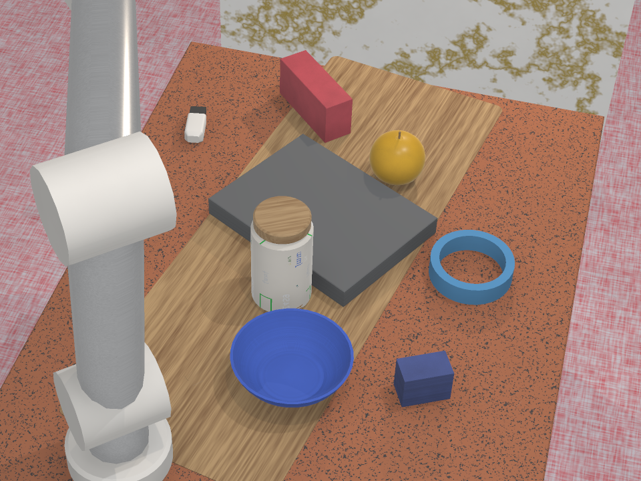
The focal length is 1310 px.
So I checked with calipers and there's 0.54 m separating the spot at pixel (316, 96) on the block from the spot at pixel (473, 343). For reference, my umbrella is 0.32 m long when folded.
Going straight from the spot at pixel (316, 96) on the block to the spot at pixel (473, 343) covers 0.54 m.
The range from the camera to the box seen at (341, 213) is 2.1 m.
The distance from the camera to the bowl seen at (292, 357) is 1.93 m.
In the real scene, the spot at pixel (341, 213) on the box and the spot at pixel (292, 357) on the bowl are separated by 0.29 m, point to point.
